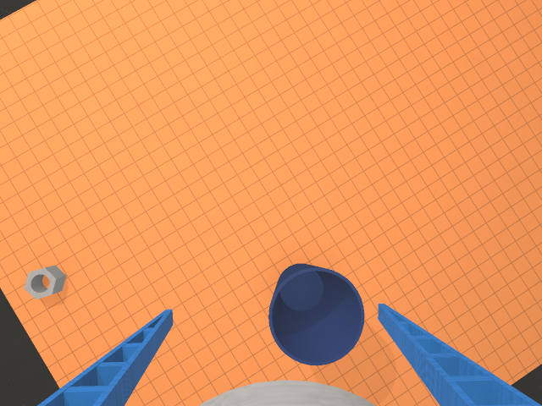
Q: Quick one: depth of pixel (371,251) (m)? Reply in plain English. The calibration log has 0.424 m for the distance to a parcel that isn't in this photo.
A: 0.352 m from the camera.
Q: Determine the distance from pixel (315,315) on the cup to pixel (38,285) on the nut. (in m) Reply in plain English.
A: My estimate is 0.326 m.
